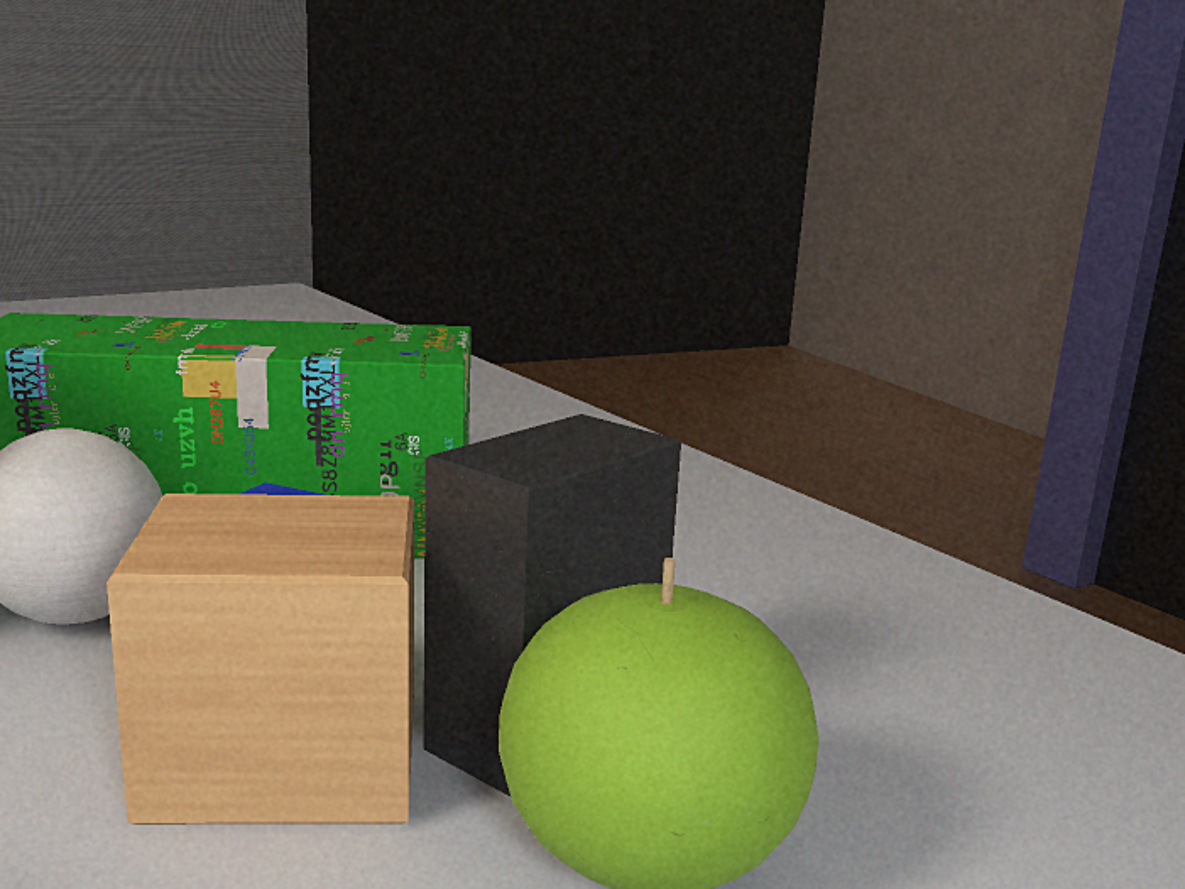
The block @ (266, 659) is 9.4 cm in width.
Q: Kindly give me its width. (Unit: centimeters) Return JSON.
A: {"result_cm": 9.4}
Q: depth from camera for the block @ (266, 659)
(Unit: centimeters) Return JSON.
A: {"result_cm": 39.4}
